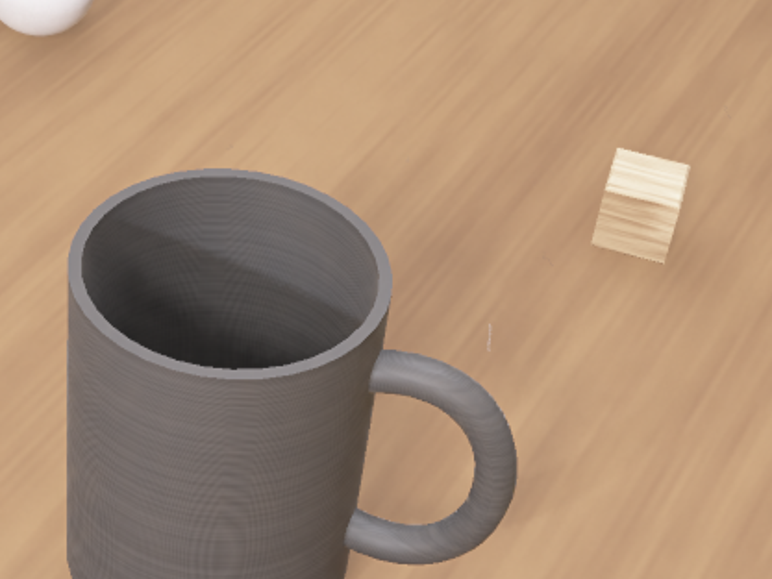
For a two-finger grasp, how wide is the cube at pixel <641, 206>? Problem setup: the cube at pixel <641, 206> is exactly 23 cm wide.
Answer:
I think there's been a mix-up: it looks like 23 millimetres, not 23 cm.
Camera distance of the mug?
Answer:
~399 millimetres
